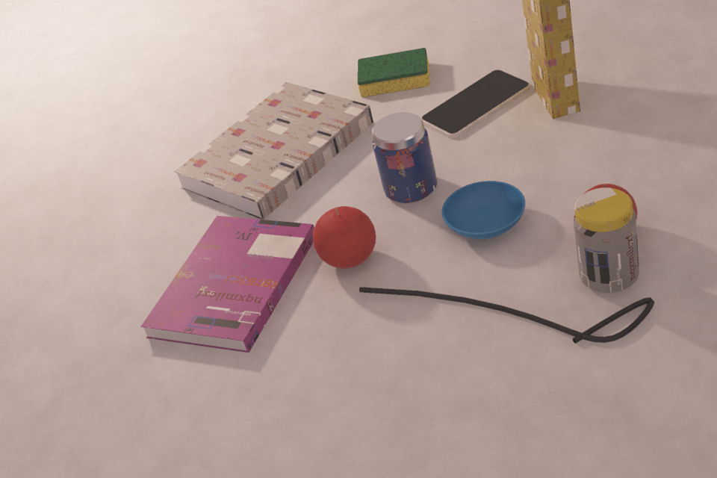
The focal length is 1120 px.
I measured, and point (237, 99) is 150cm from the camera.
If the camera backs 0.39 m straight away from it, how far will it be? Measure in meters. 1.89 m.
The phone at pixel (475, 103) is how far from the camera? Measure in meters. Around 1.36 m.
